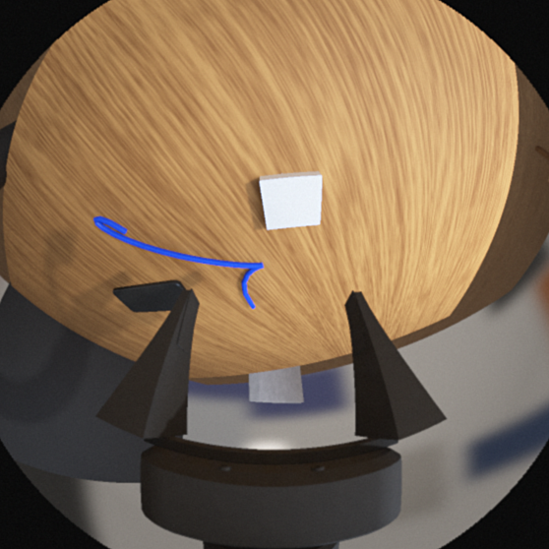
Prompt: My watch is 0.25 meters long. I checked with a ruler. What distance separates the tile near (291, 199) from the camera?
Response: 0.158 meters.

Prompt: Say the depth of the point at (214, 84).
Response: 0.088 meters.

